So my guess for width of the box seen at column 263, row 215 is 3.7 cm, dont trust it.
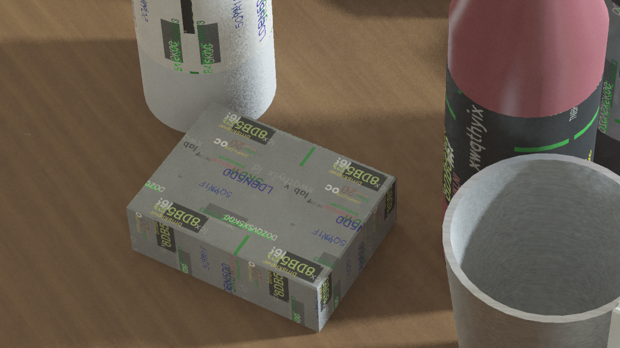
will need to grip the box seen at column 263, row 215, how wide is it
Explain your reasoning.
Distance ≈ 83.4 cm
Edges: (159, 167), (369, 259)
Apparent size = √((369 - 159)² + (259 - 167)²) = 229 px
Focal length ≈ 2000 px
Real size = distance · apparent size / focal length = 83.4 · 229 / 2000 = 9.5 cm
